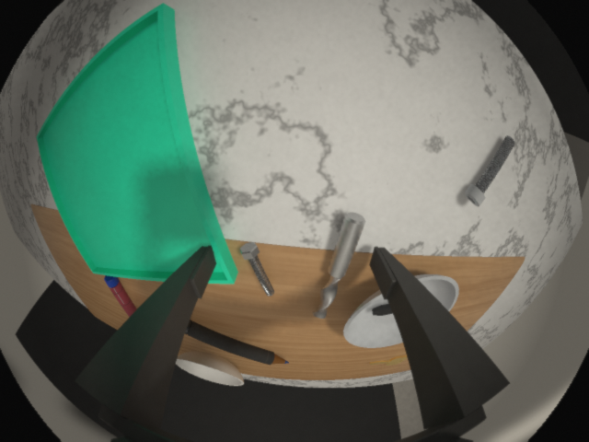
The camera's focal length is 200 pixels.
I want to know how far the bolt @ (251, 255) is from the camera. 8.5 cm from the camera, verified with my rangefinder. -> 8.5 cm
